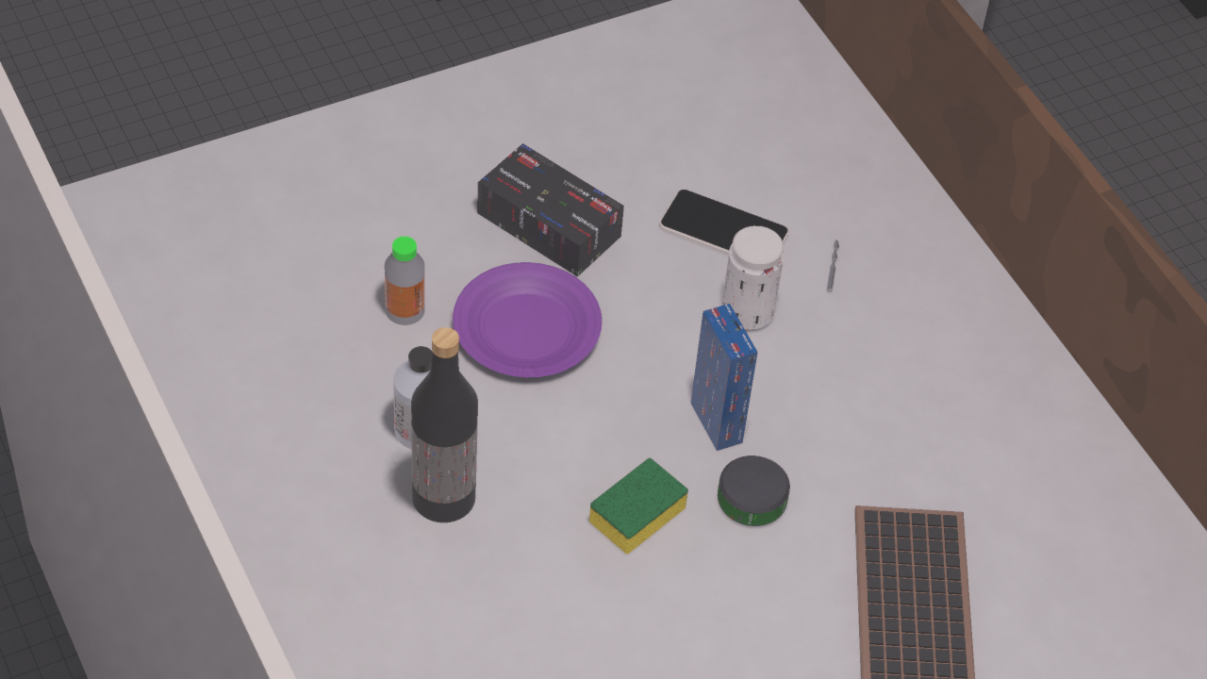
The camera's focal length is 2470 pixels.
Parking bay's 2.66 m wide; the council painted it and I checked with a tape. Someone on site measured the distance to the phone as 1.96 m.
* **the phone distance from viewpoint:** 1.96 m
